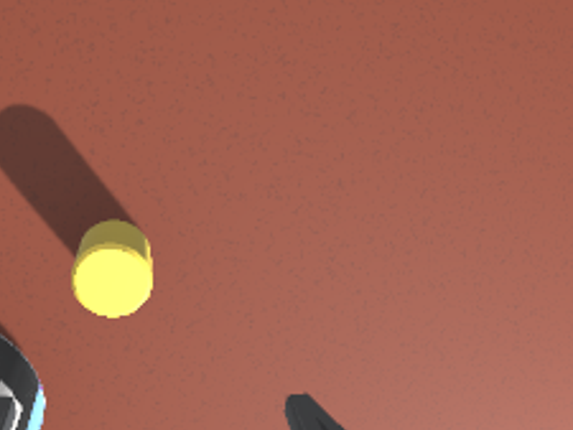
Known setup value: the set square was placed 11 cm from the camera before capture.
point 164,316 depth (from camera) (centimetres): 17.4
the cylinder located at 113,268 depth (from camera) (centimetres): 14
